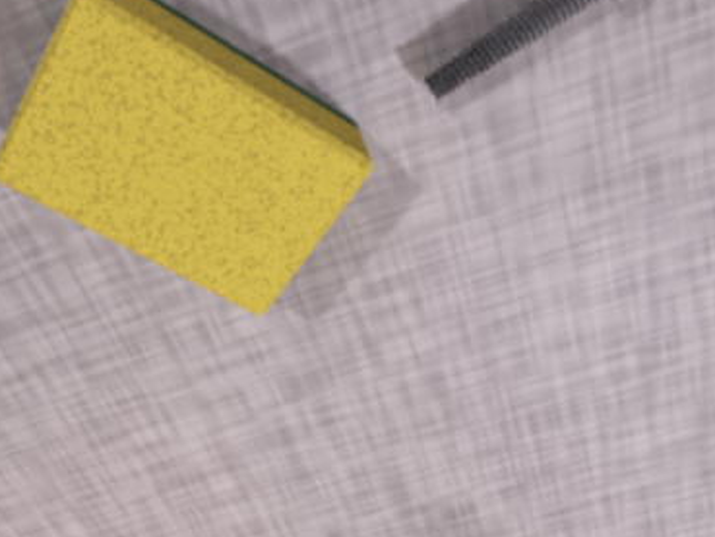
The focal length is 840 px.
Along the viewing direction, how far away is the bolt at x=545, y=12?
Approximately 0.231 m.
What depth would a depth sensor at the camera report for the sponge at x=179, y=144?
Approximately 0.212 m.
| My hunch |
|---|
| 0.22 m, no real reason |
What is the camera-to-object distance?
Approximately 0.212 m.
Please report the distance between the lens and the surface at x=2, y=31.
Approximately 0.221 m.
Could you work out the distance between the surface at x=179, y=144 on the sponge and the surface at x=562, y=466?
Approximately 0.199 m.
